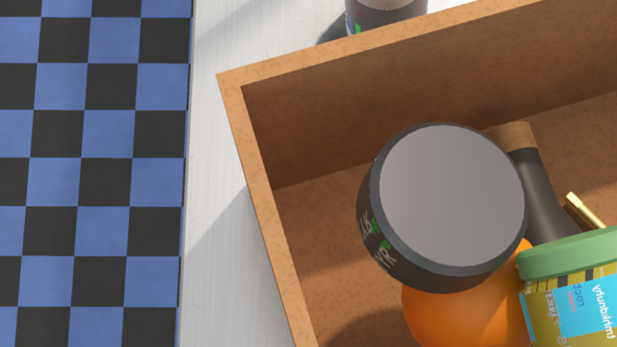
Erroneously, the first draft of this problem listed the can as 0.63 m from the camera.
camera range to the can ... 0.78 m.
